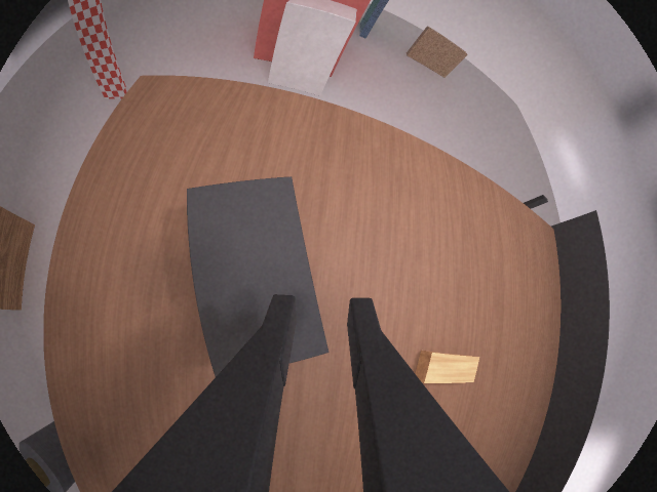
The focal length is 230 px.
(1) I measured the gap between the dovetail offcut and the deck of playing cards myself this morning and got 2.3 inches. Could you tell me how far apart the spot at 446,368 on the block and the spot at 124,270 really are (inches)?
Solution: approx. 13.2 inches
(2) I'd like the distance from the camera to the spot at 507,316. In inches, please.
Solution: approx. 11.4 inches
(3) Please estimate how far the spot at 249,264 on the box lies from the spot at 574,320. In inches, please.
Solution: approx. 30.5 inches
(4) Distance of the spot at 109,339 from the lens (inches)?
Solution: approx. 5 inches
